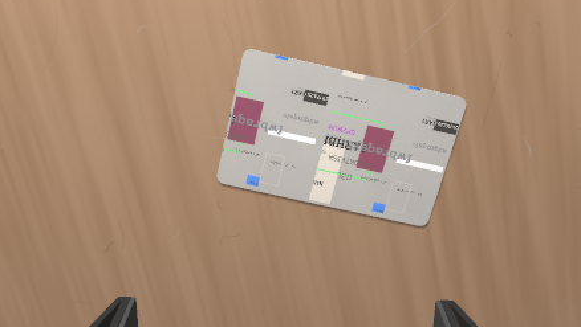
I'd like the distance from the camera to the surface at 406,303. 27.6 cm
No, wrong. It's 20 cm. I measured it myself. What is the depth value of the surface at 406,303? 20 cm
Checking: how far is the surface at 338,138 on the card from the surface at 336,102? 1 cm
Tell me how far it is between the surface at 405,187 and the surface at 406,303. 3.8 cm
